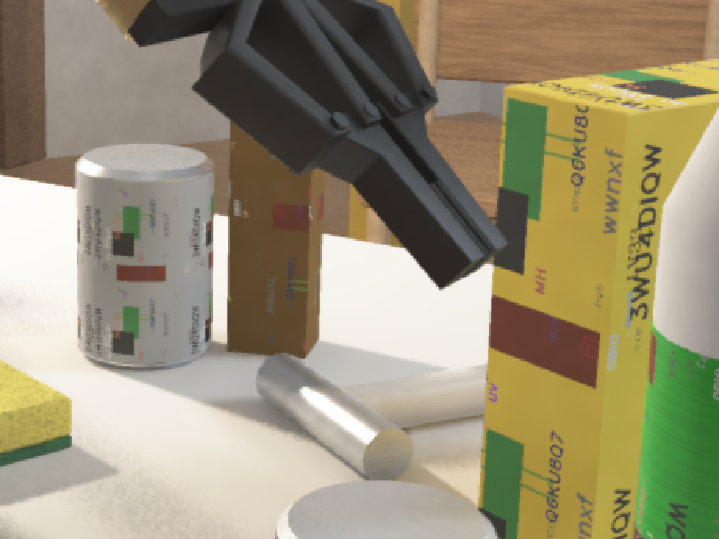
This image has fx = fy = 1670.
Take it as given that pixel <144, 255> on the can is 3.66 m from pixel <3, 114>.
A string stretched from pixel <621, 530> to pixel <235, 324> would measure 0.363 m.
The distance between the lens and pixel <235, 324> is 1.095 m.
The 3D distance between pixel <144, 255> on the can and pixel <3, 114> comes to 3.66 m.
